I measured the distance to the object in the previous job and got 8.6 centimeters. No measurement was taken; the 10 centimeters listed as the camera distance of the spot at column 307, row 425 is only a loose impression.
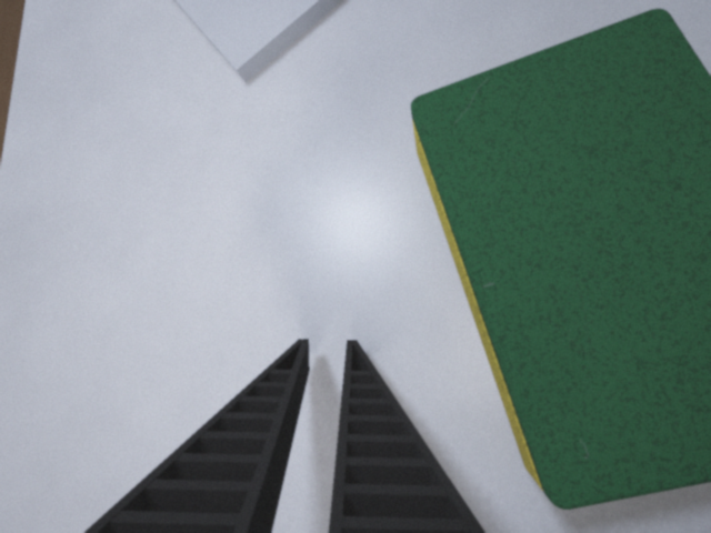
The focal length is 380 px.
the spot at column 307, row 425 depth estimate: 12.3 centimeters
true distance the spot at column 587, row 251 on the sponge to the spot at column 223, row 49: 15.6 centimeters
